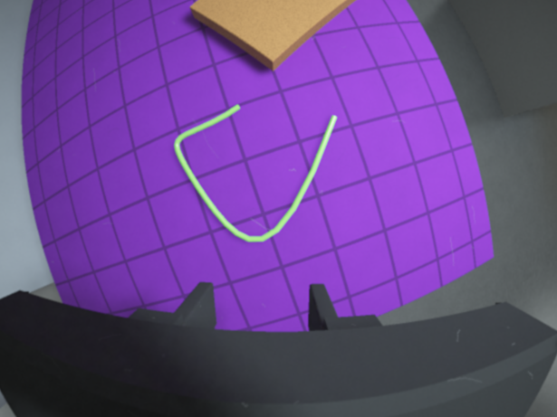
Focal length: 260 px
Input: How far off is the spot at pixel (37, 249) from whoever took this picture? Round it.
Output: 40 cm
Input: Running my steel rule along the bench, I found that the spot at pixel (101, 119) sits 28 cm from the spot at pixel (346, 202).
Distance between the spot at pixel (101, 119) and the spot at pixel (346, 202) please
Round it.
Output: 28 cm
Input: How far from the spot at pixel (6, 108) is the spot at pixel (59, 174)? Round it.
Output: 43 cm
